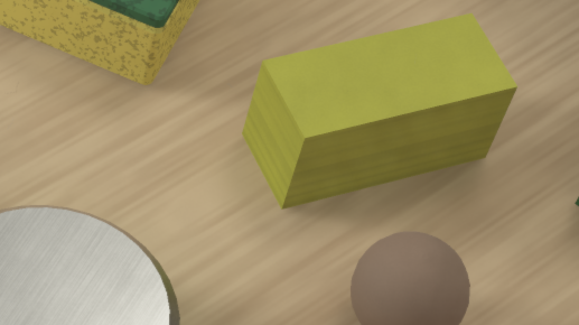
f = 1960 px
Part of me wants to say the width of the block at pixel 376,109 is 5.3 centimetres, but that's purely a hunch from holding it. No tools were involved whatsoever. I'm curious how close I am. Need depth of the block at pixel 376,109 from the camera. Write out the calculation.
True size ≈ 5.3 cm
Edges: (361, 38), (397, 180)
Apparent size = √((397 − 361)² + (180 − 38)²) = 146 px
Depth = focal length × true size / apparent size = 1960 × 5.3 / 146 = 71.2 cm
